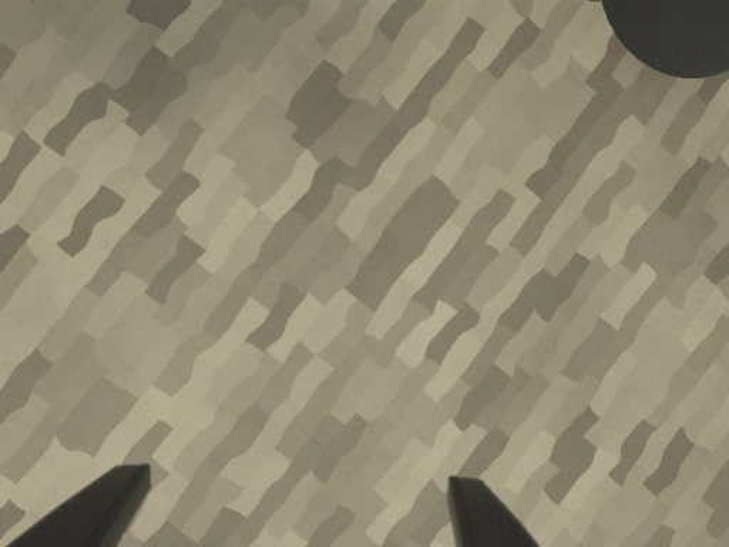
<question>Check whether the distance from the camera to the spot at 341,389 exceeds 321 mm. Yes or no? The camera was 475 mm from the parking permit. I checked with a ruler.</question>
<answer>no</answer>
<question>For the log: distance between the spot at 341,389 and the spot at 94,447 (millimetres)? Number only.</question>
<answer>94</answer>
